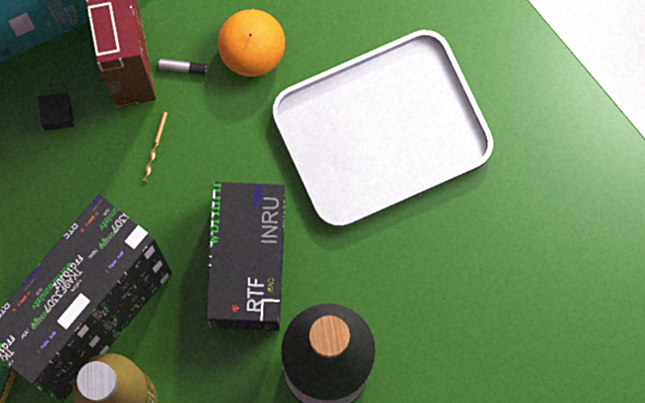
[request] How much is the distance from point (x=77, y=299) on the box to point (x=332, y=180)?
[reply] 0.32 metres.
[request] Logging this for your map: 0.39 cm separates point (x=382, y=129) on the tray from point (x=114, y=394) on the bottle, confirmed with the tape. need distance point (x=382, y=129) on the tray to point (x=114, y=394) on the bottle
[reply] 0.39 cm can't be right. It looks like about 0.39 metres.
